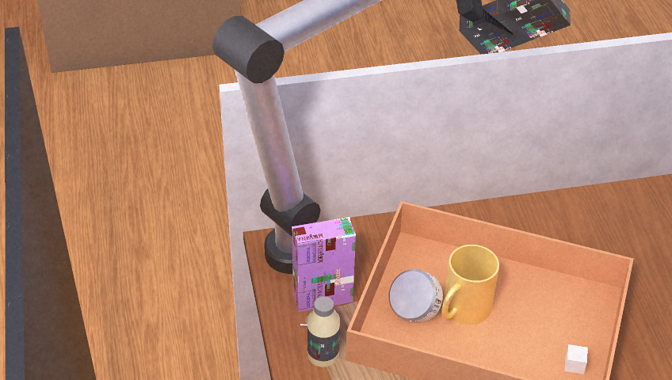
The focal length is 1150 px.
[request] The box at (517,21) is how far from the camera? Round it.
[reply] 2.1 m
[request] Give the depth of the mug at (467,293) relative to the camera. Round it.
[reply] 1.8 m
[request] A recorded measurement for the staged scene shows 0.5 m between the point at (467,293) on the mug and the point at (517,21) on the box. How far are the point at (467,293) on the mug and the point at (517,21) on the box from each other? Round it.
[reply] 0.5 m
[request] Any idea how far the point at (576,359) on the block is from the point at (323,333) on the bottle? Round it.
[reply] 0.4 m
